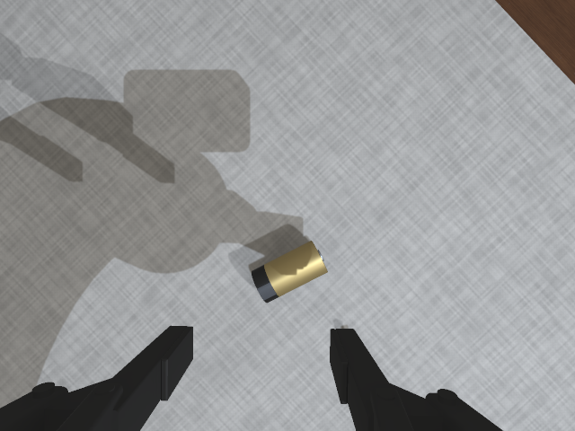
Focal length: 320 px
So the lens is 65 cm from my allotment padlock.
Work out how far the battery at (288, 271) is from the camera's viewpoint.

22 cm.

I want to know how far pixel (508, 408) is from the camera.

25 cm.

